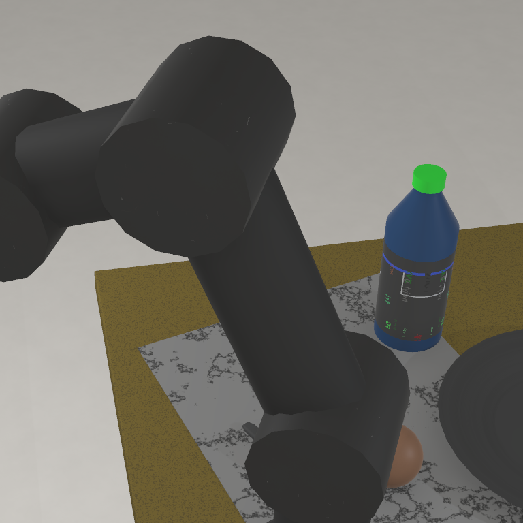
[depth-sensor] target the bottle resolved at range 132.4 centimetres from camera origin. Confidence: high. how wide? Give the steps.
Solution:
Depth ≈ 132.4 cm (as stated)
Edge pixels: (383, 252), (453, 263)
Span in the image = √((453 - 383)² + (263 - 252)²) = 71 px
Focal length ≈ 1140 px
Real span = depth × span in the image / focal length = 132.4 × 71 / 1140 = 8.2 cm
